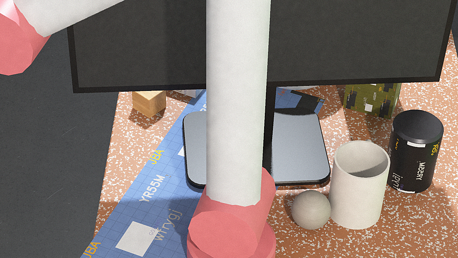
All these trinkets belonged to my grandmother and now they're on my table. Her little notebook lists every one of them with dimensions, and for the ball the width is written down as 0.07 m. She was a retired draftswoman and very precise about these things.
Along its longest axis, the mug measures 0.16 m.
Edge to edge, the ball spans 0.07 m.
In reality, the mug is 0.1 m wide.
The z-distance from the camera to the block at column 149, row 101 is 1.97 m.
